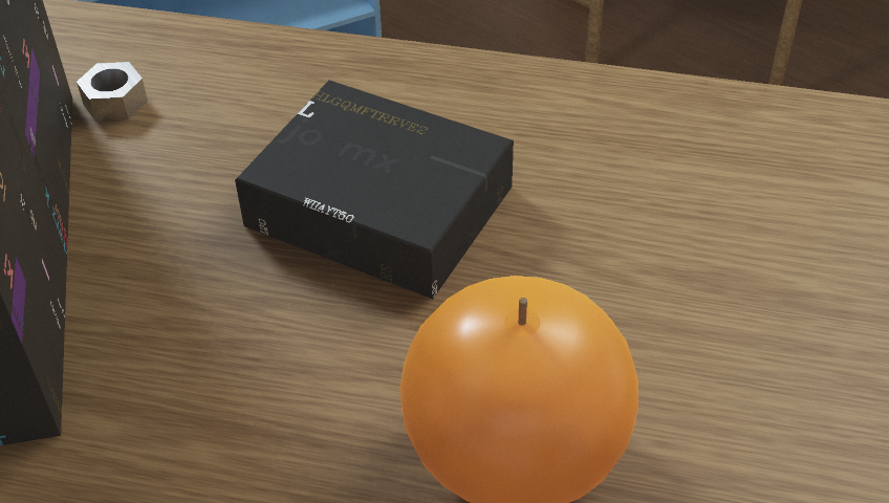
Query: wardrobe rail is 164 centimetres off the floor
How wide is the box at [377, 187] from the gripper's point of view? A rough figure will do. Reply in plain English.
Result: Approximately 9 centimetres.
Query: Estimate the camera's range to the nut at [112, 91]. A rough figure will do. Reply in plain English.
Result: I'd say 54 centimetres.
